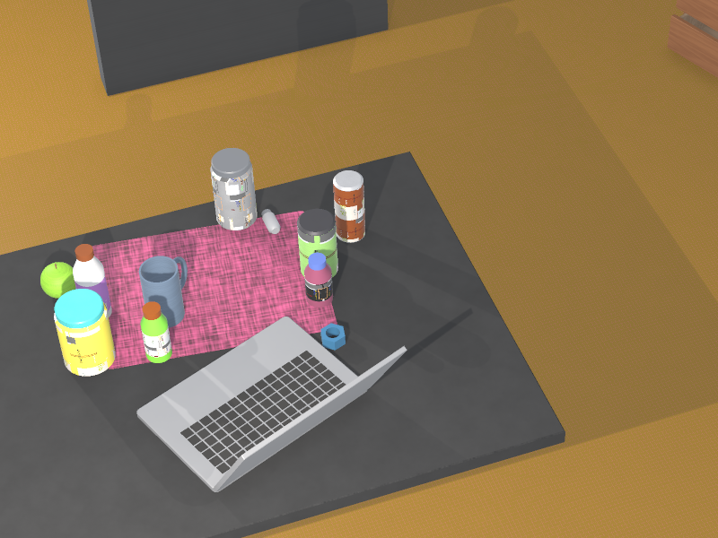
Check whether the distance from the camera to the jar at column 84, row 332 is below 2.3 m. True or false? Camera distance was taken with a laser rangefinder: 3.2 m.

false

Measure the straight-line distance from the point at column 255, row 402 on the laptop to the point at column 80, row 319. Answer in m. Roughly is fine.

0.4

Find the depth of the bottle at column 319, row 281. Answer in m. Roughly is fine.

3.4

